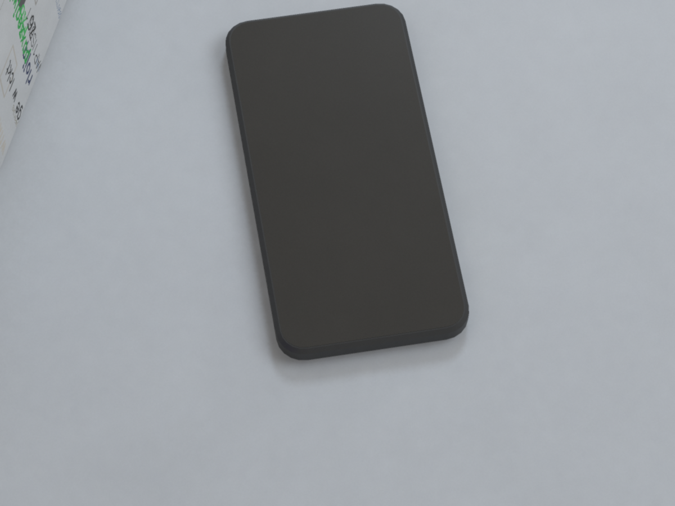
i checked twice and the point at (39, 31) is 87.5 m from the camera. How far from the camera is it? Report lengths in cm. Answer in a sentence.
That 87.5 m doesn't fit this picture. I'd estimate 87.5cm.
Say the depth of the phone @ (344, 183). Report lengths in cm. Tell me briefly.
85.6cm or so.
